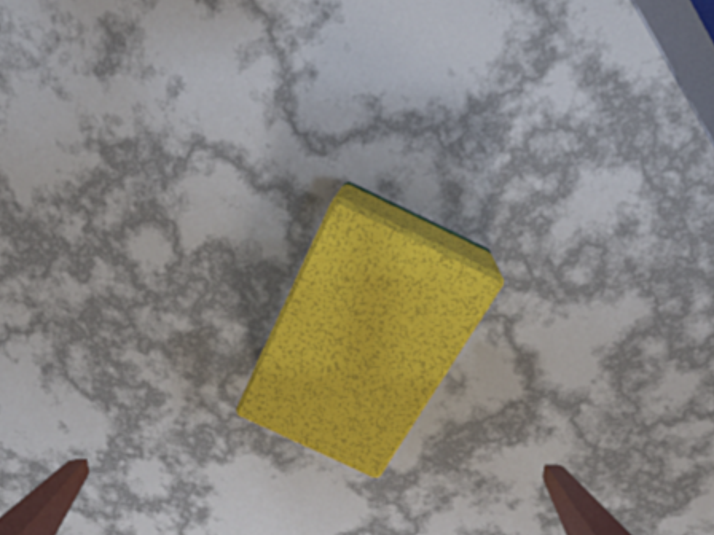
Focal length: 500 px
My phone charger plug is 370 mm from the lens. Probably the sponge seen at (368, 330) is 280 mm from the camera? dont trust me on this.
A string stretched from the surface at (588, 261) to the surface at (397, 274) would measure 87 mm.
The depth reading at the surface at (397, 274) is 186 mm.
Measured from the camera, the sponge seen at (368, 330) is 195 mm away.
